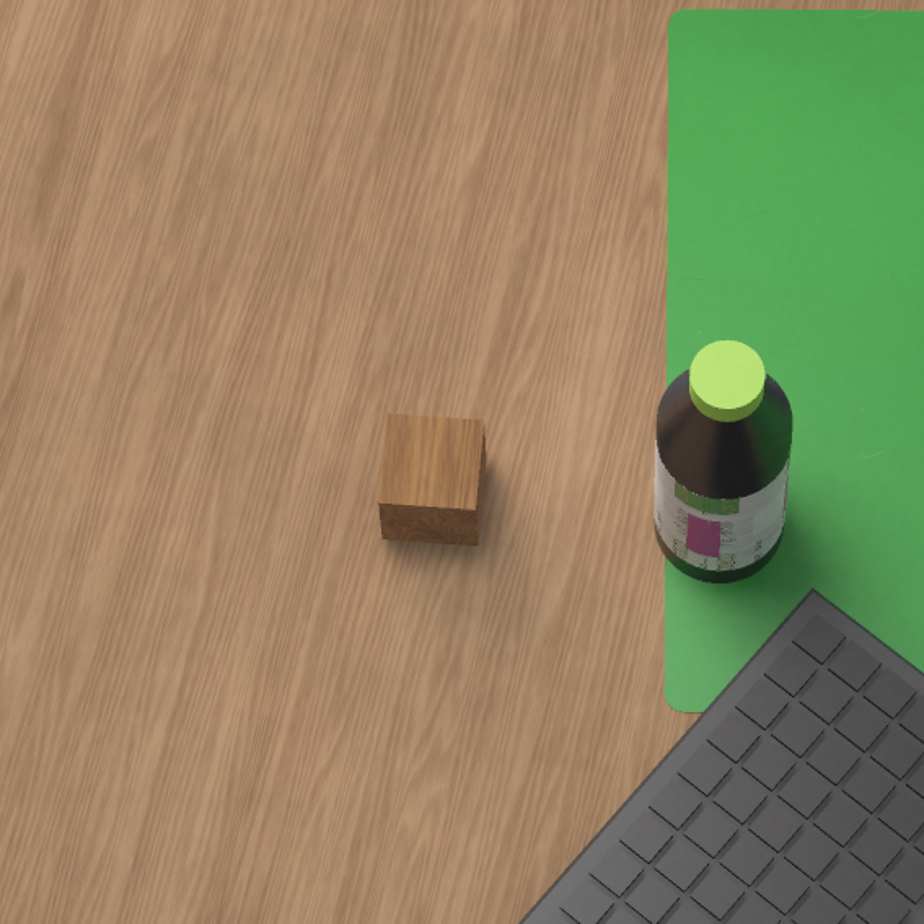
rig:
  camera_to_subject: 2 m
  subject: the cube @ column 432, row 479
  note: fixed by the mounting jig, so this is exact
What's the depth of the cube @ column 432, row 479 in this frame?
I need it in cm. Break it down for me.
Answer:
Distance from the camera: about 200.0 cm, as given
So the depth is 200.0 cm.
